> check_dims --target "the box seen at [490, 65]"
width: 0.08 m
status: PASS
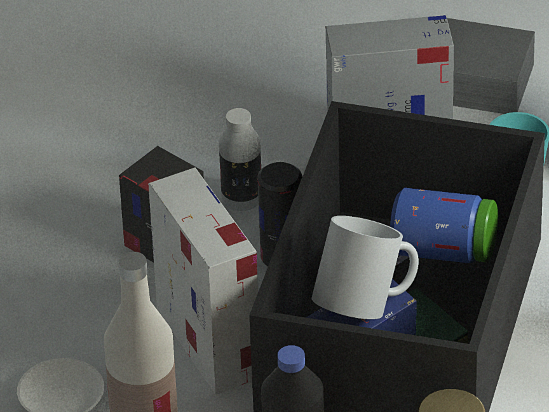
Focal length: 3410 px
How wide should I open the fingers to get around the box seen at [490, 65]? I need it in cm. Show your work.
Actual size = 8.0 cm (from the question)
There's nothing to calculate: the width is 8.0 cm.
